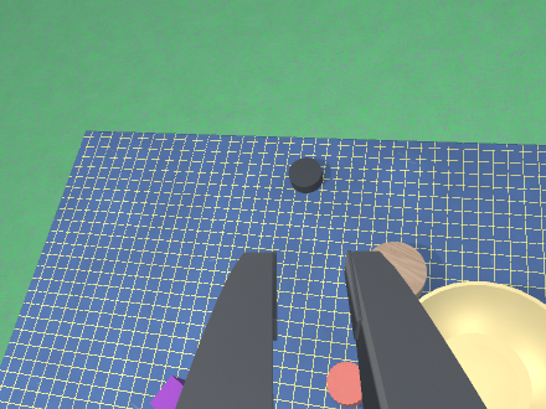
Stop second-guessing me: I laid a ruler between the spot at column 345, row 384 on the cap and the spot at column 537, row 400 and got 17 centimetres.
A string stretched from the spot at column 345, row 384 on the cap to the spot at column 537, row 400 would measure 17 centimetres.
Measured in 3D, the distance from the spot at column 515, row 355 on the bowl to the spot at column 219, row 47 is 166.6 centimetres.
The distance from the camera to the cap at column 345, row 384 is 47.1 centimetres.
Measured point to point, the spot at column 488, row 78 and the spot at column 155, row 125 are 112.2 centimetres apart.
